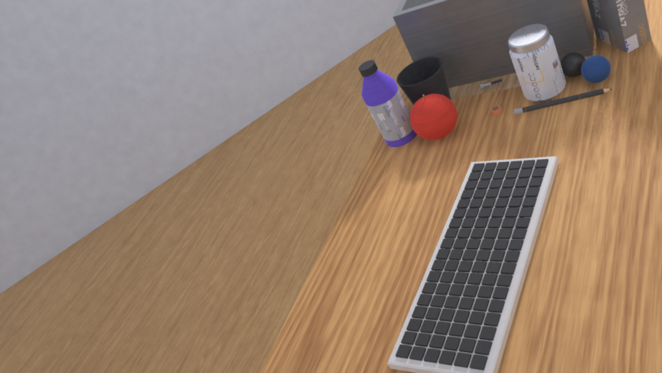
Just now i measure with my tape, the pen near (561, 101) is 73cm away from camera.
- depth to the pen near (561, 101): 73cm
